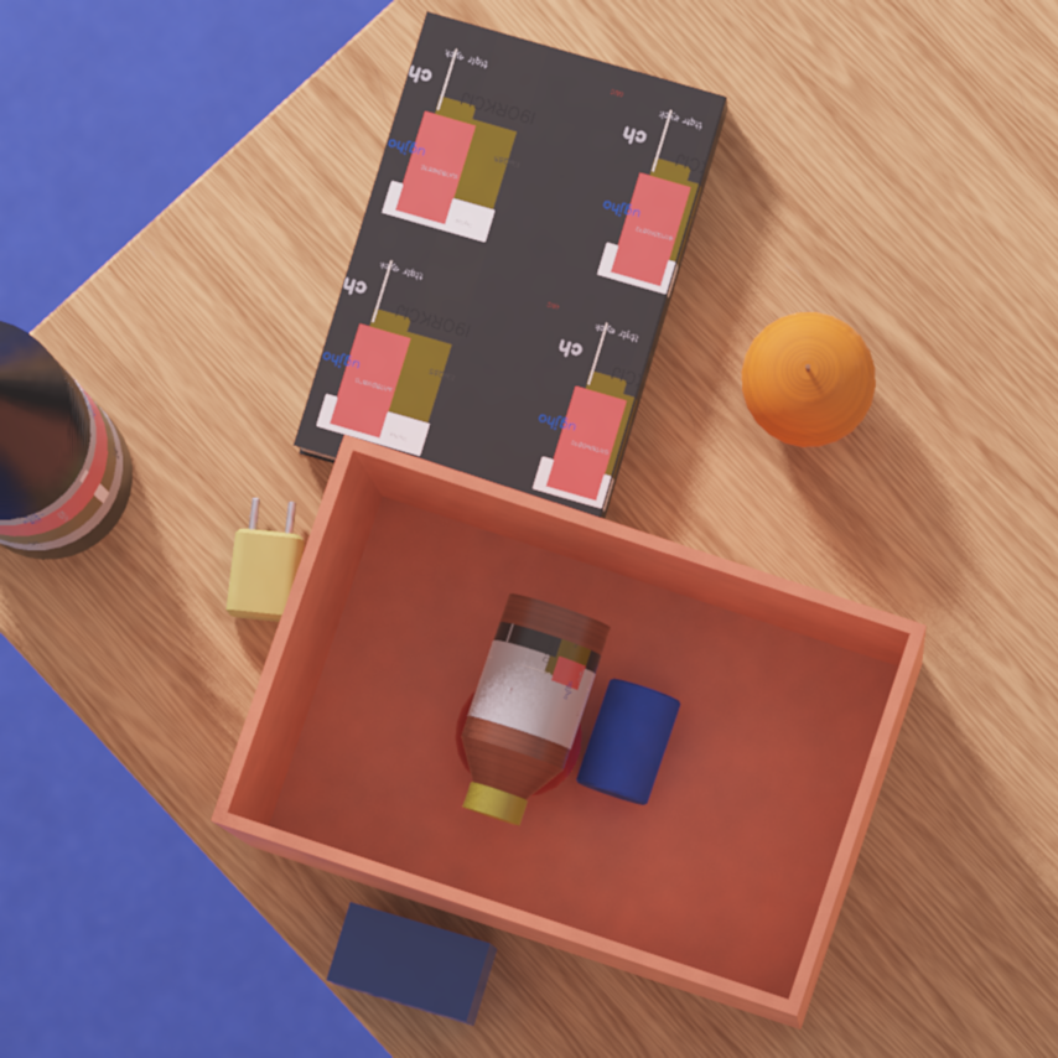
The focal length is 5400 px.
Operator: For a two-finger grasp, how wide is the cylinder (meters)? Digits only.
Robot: 0.04
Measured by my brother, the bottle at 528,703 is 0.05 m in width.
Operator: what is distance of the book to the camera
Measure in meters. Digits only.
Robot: 2.61
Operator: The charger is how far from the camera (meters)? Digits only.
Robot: 2.6
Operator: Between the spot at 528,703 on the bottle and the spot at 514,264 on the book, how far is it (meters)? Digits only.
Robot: 0.24
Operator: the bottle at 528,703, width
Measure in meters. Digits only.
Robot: 0.05
